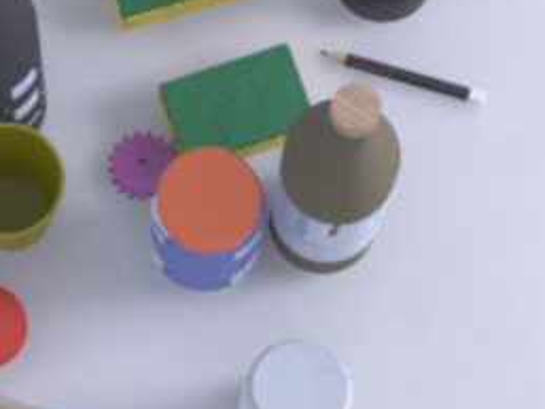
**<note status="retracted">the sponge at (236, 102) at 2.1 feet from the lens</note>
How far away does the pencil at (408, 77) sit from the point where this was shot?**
~6.5 feet

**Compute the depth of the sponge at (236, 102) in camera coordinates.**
~6.4 feet

